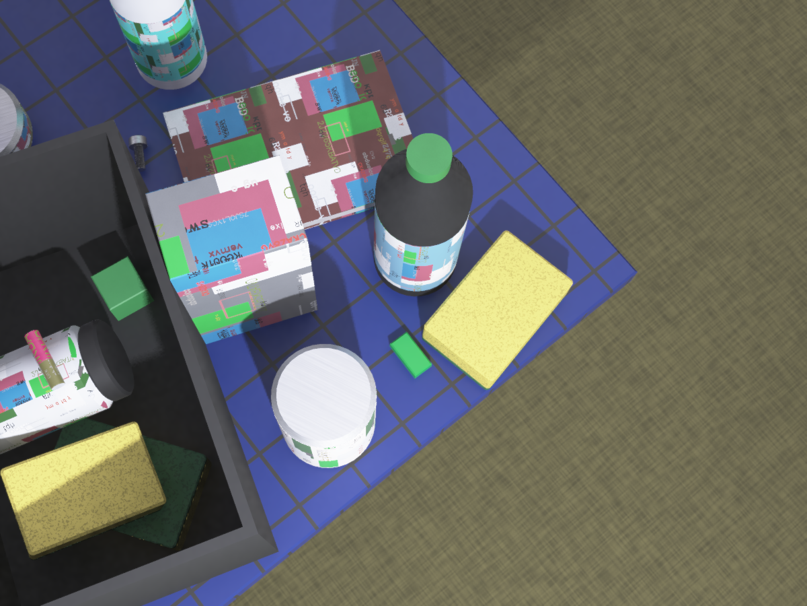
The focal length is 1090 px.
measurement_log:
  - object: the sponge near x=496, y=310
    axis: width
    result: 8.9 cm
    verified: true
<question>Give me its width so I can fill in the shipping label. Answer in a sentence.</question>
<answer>The span of the sponge near x=496, y=310 from edge to edge is 8.9 cm.</answer>
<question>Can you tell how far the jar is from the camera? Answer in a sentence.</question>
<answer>The z-distance from the camera to the jar is 97.4 cm.</answer>
